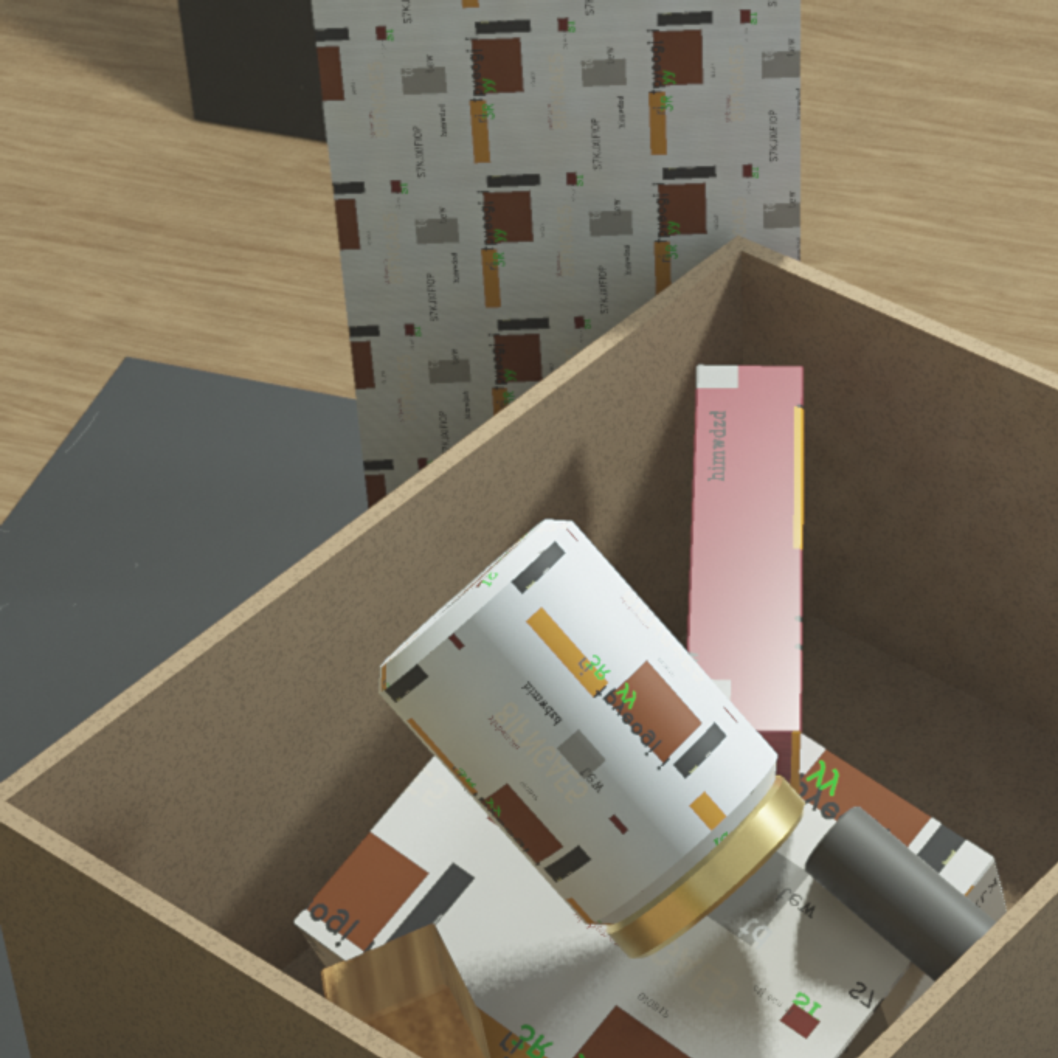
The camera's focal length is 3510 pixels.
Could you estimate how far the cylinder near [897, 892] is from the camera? Approximately 115.8 cm.
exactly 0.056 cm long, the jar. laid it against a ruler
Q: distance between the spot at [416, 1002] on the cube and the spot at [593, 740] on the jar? Estimated: 10.9 cm.
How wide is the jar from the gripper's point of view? Something like 8.2 cm.
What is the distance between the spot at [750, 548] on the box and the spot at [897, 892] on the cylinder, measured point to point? Close to 14.7 cm.
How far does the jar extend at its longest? Roughly 12.8 cm. The 0.056 cm figure must have the wrong number or unit.
